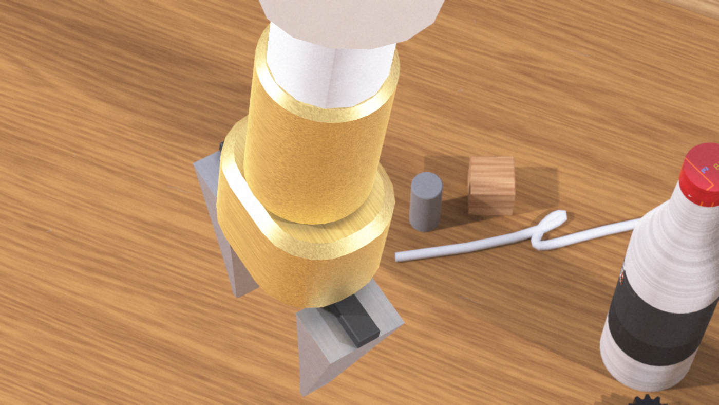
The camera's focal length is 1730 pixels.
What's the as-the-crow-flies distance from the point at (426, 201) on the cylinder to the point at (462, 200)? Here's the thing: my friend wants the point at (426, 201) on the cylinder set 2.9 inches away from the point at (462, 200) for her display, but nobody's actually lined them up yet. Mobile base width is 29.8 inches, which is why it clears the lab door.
2.2 inches.
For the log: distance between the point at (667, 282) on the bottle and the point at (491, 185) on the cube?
7.6 inches.
